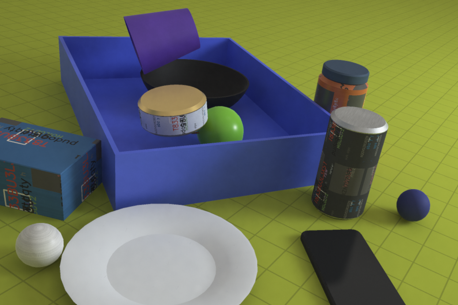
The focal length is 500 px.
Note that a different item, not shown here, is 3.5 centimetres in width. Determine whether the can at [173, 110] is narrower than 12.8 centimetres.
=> Yes.
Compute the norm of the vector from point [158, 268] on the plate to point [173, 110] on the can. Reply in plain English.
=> My estimate is 20.4 centimetres.
